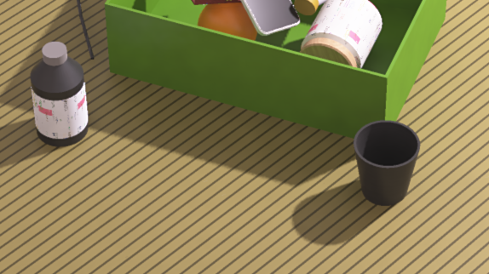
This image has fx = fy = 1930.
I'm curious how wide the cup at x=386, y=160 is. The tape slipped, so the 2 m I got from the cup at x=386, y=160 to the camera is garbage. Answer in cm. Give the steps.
Distance: about 230.9 cm
Opposite edges: (357, 162), (415, 162)
Size in pixels = 415 - 357 = 58 px
Actual size = distance * size in pixels / focal length = 230.9 * 58 / 1930 = 6.9 cm
